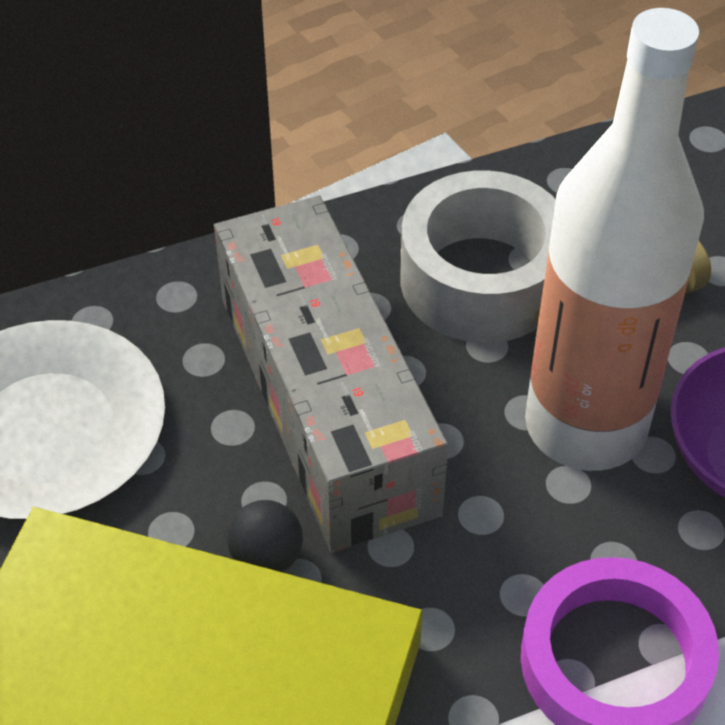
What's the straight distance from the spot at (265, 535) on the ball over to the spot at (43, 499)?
5.6 inches.
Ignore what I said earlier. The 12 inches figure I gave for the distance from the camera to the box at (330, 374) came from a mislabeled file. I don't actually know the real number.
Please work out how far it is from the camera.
32.7 inches.
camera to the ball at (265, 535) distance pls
31.7 inches.
